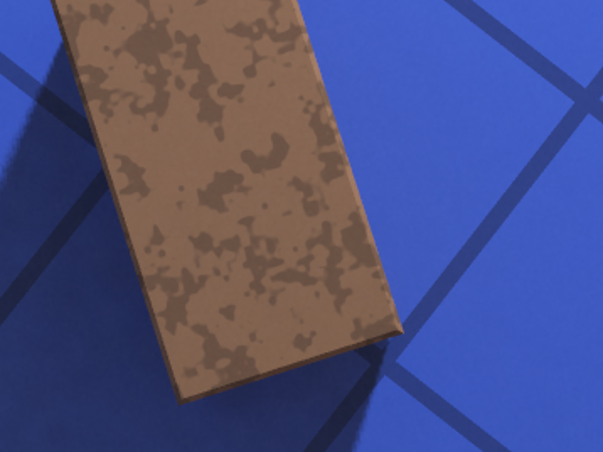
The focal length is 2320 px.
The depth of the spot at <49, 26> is 397 mm.
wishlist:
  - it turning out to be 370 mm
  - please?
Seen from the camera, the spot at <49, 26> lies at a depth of 397 mm.
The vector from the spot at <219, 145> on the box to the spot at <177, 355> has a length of 31 mm.
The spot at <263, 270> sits 338 mm from the camera.
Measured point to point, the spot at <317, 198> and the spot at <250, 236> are 11 mm apart.
